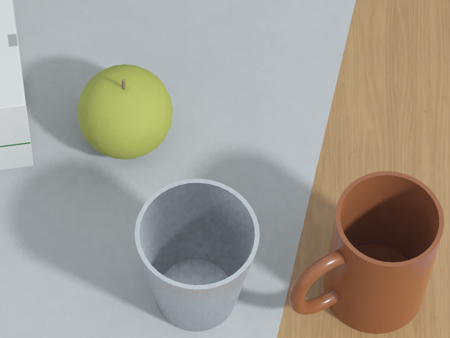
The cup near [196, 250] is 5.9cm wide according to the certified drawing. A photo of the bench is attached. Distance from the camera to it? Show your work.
Real size ≈ 5.9 cm (from the question)
Opposite edges: (145, 272), (259, 232)
Apparent size = √((259 - 145)² + (272 - 232)²) = 121 px
Focal length ≈ 1710 px
Depth = focal length × real size / apparent size = 1710 × 5.9 / 121 = 83.4 cm
